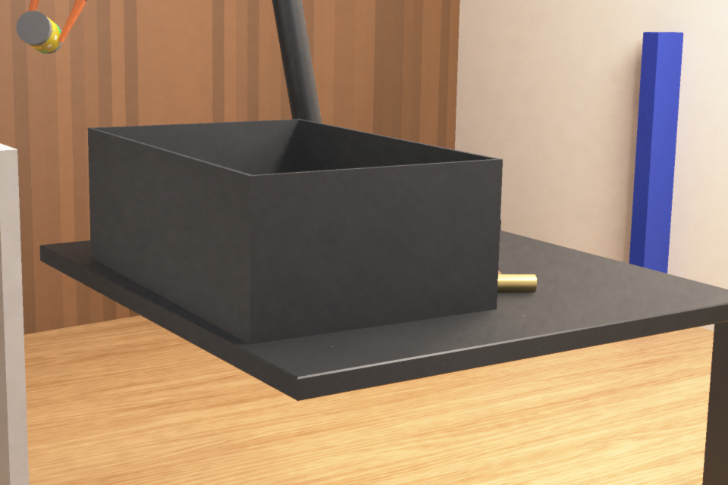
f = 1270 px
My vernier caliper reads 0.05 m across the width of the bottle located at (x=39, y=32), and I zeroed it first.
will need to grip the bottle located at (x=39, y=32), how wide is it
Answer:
0.05 m, as you mentioned.
